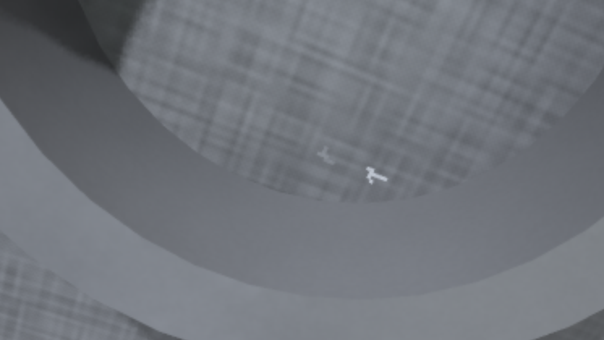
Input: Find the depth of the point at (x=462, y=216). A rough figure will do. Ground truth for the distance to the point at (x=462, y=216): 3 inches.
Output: 3 inches
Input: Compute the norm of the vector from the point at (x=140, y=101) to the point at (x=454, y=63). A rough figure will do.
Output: 2 inches
